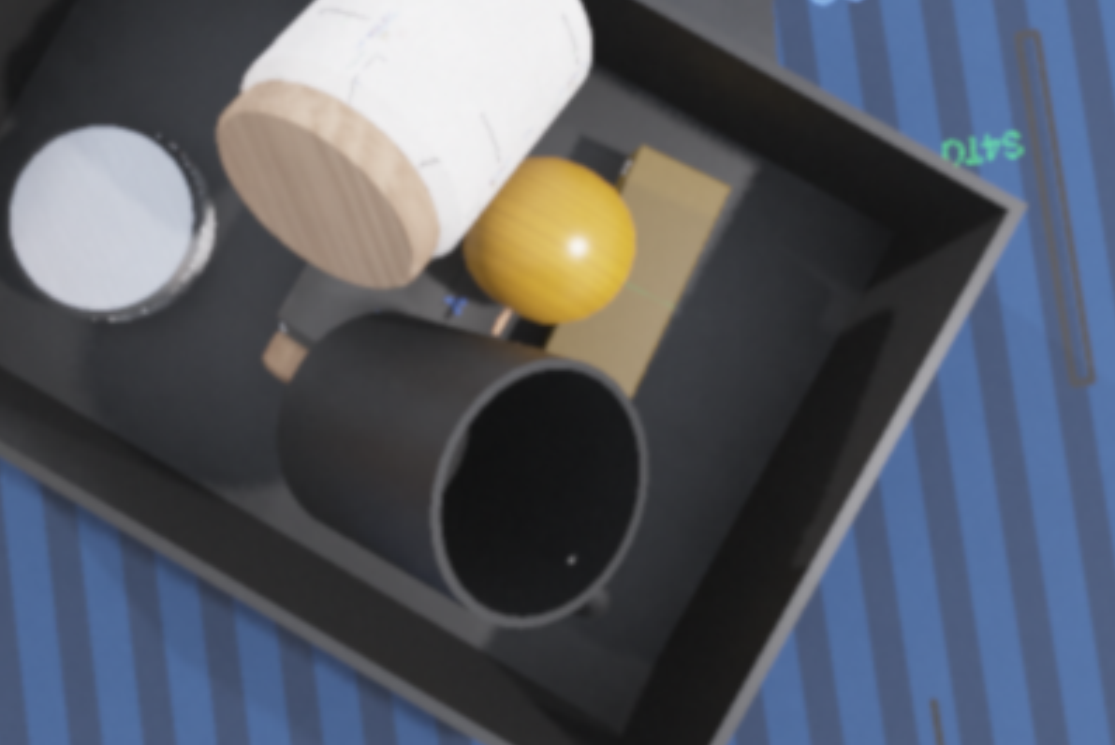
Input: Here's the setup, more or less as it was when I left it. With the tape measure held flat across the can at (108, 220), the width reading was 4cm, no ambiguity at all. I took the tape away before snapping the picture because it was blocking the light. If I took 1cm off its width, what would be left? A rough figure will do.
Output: 3cm.
